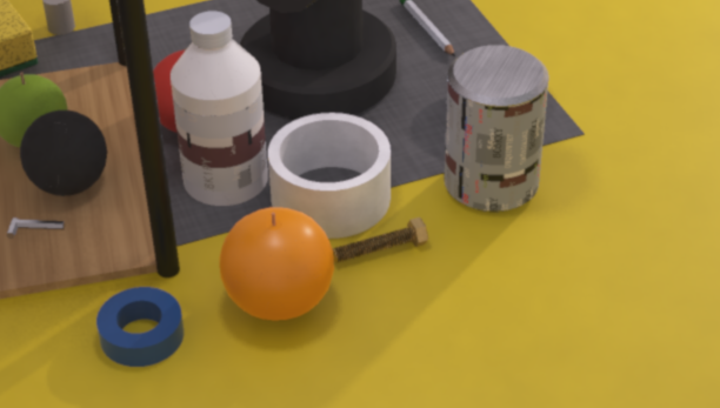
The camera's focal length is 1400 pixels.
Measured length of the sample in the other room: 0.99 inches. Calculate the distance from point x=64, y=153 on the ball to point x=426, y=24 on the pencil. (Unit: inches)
14.8 inches
